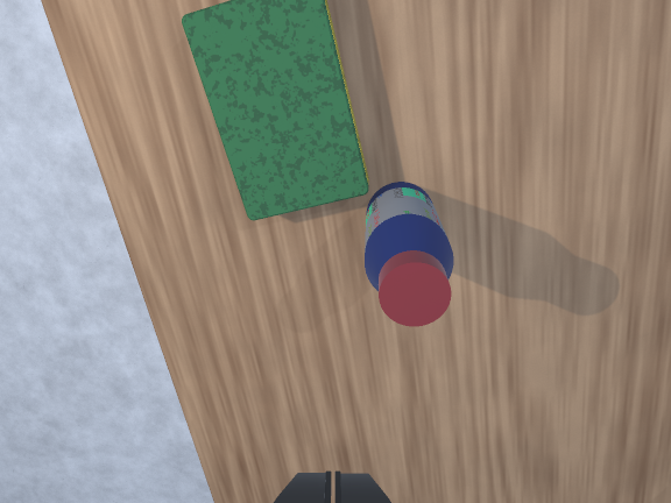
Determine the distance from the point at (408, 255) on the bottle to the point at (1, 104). ~1238 mm
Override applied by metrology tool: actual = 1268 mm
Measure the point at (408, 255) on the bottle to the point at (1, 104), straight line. The answer is 1268 mm.
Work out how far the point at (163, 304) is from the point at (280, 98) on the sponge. I get 178 mm.
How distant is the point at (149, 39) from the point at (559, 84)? It comes to 239 mm.
